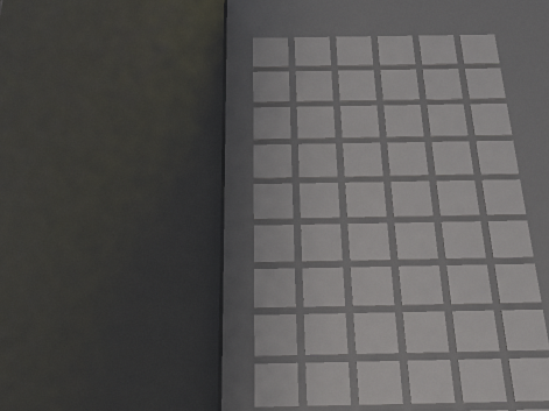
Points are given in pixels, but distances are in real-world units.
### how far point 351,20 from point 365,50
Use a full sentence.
In the real scene, point 351,20 and point 365,50 are separated by 1.9 cm, point to point.

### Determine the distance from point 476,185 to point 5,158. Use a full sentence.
A string stretched from point 476,185 to point 5,158 would measure 23.5 cm.

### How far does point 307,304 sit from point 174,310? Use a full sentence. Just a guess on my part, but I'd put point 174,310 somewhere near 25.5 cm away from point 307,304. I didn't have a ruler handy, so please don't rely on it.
Taking depth into account, point 174,310 and point 307,304 are 8.2 cm apart.

